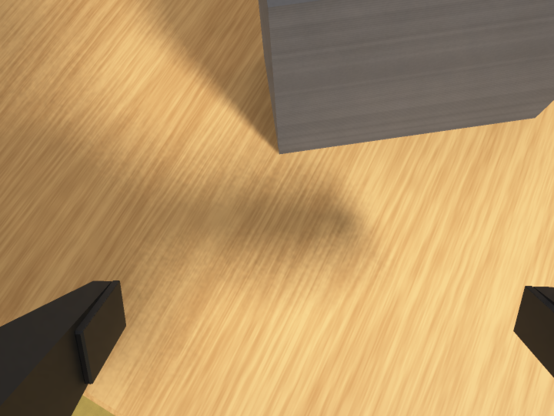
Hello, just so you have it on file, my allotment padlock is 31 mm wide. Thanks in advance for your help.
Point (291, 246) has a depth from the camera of 141 mm.
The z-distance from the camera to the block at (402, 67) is 113 mm.
